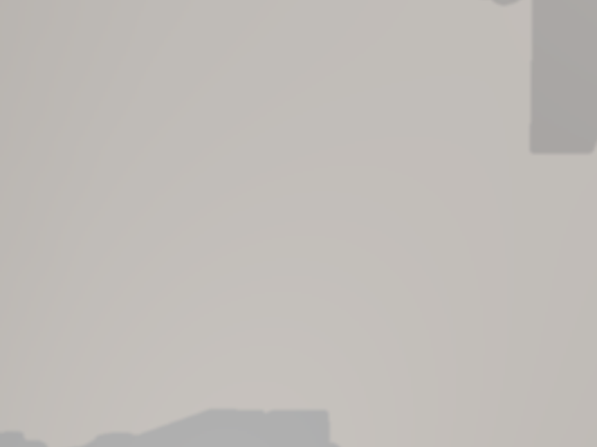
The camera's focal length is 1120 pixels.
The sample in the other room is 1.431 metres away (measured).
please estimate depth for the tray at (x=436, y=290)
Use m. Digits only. 0.162
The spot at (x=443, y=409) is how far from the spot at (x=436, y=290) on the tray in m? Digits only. 0.02
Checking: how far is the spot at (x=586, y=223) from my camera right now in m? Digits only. 0.155
